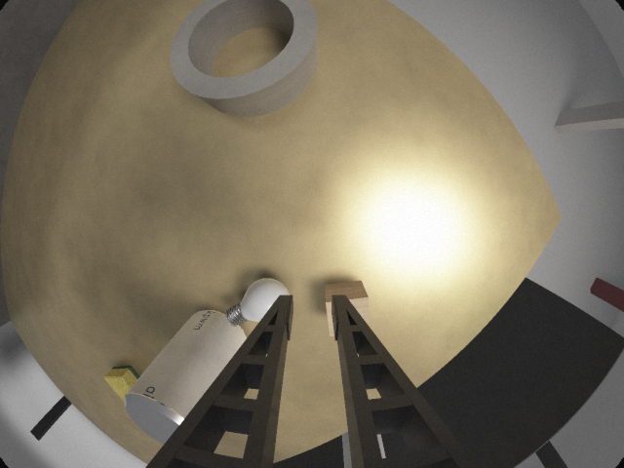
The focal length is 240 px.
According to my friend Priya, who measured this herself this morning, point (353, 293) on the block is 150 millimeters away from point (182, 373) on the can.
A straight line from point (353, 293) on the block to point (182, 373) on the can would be 150 millimeters long.
